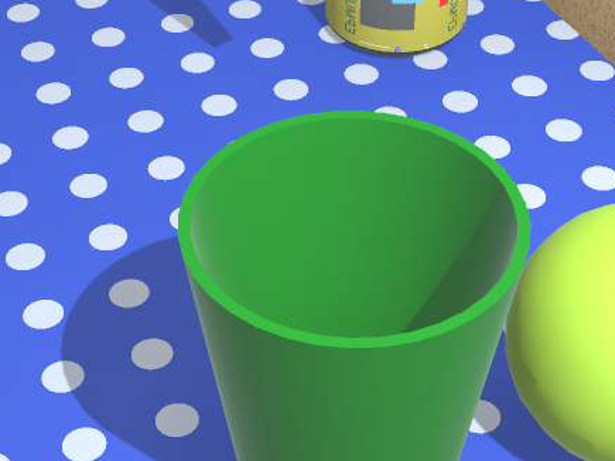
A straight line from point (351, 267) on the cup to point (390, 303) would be 0.015 metres long.
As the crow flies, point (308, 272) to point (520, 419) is 0.077 metres.
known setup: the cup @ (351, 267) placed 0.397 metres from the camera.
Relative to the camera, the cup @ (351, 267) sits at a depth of 0.397 metres.
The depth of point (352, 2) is 0.533 metres.
